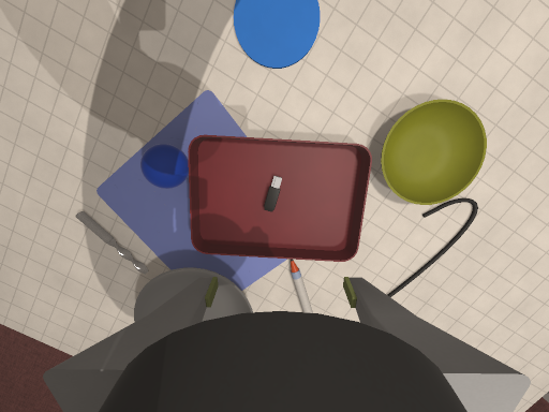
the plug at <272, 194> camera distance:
314 millimeters
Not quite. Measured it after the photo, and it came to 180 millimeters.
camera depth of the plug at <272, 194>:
180 millimeters
